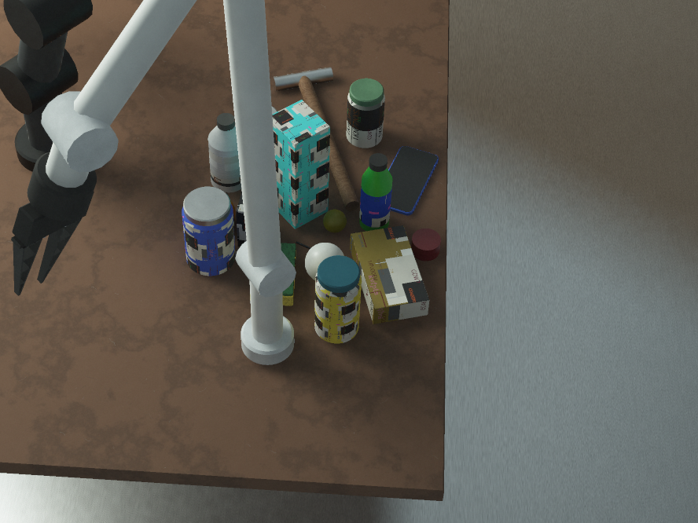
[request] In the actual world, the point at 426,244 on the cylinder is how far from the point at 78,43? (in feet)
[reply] 2.7
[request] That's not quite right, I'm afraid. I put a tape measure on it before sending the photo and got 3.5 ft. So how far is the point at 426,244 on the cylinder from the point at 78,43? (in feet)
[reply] 3.5
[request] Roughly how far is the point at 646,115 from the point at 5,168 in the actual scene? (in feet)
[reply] 8.5
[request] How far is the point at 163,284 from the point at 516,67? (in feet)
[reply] 8.2
